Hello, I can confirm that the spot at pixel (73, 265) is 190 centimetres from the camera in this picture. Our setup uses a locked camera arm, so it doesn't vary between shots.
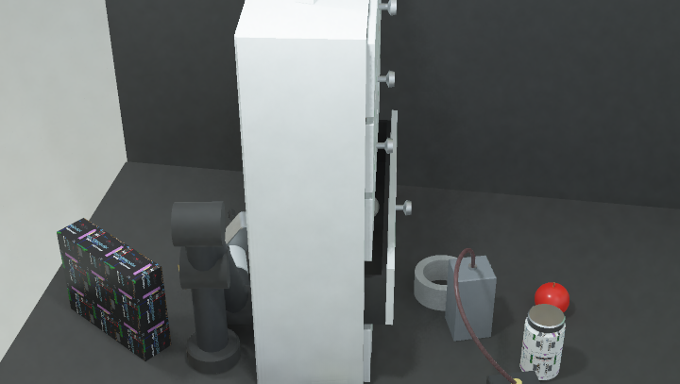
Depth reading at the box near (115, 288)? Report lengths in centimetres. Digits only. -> 182
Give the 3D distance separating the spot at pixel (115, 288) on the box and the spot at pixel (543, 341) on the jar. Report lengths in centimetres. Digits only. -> 73
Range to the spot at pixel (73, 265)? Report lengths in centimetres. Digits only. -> 190
